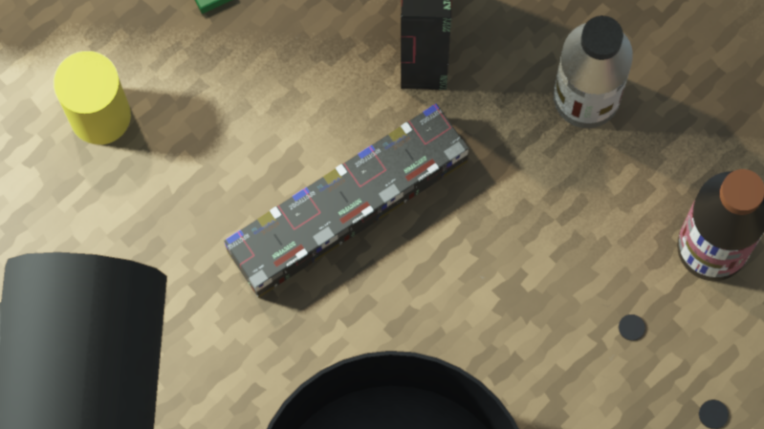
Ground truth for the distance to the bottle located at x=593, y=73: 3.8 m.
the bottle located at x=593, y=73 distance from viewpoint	3.8 m.
